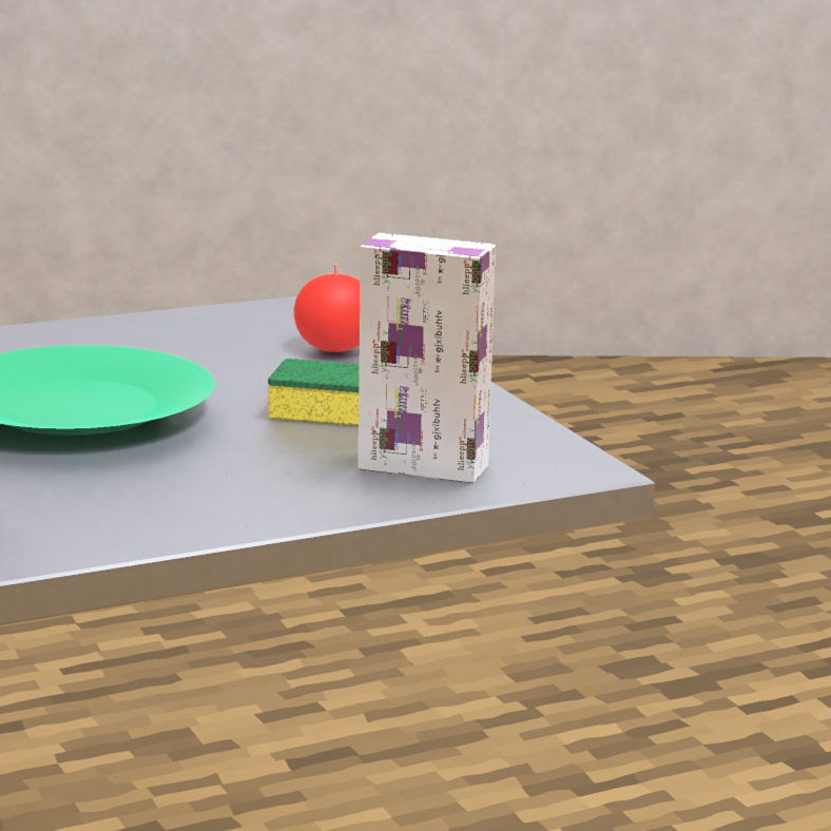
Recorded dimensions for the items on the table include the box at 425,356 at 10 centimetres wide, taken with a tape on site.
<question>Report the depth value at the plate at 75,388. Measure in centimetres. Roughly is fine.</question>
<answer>approximately 187 centimetres</answer>
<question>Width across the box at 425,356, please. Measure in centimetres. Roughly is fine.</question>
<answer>10 centimetres</answer>
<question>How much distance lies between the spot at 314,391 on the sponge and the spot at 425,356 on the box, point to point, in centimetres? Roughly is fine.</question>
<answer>approximately 17 centimetres</answer>
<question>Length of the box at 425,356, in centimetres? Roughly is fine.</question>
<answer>approximately 18 centimetres</answer>
